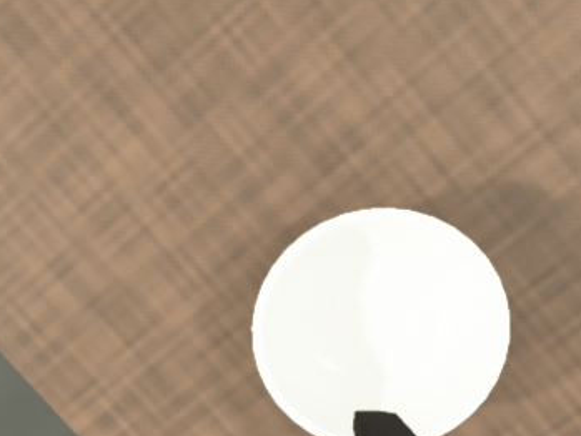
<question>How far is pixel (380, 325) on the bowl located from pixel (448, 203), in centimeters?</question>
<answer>5.1 centimetres</answer>
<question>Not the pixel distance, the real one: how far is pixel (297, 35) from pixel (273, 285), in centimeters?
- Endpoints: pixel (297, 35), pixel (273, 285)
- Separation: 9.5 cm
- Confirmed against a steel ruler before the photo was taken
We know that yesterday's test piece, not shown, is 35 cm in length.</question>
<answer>You said it's 9.5 centimetres.</answer>
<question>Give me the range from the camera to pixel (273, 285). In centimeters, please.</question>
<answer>21.2 centimetres.</answer>
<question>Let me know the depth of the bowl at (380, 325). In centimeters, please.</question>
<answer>24.1 centimetres.</answer>
